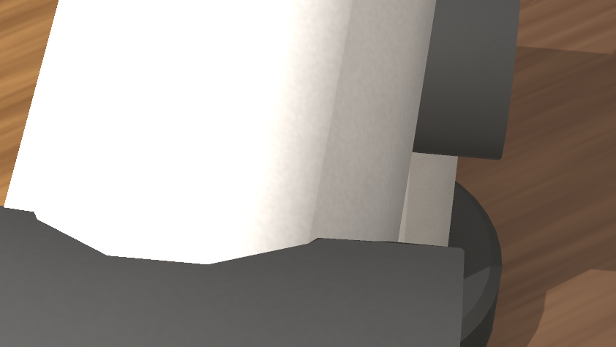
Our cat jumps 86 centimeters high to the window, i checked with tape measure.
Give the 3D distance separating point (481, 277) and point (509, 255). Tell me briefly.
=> They're about 5.2 centimeters apart.
